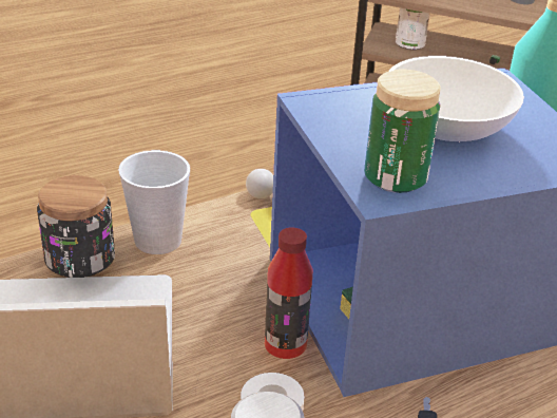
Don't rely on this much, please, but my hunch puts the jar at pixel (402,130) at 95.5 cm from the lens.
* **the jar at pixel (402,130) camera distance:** 83.3 cm
